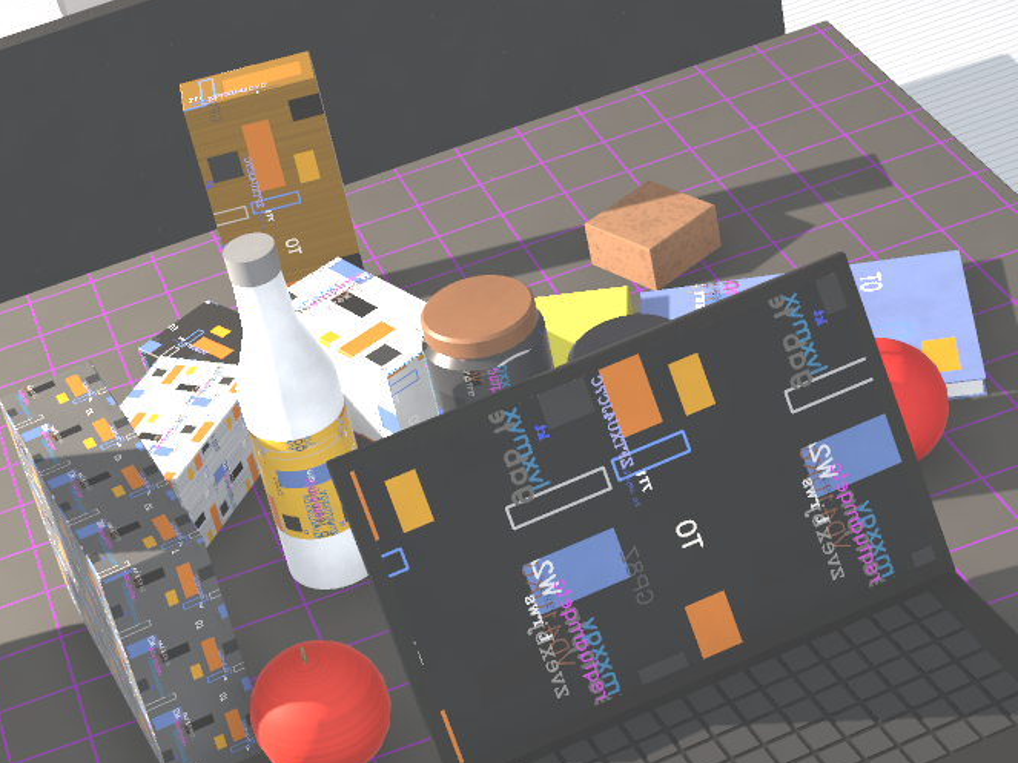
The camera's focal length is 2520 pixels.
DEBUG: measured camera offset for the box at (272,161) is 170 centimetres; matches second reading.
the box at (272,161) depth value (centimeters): 170
